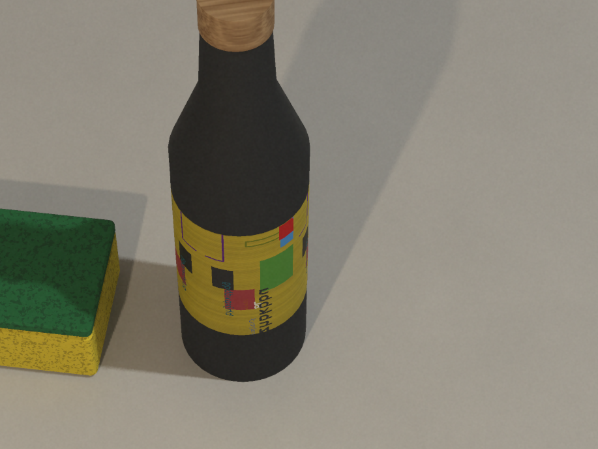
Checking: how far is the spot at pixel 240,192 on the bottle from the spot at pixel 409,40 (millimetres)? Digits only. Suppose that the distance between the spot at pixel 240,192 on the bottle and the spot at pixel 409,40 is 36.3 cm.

363

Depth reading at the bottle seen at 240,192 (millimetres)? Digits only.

1027

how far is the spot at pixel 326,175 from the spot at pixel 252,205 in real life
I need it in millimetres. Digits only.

249

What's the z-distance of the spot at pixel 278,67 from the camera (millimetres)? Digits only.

1336

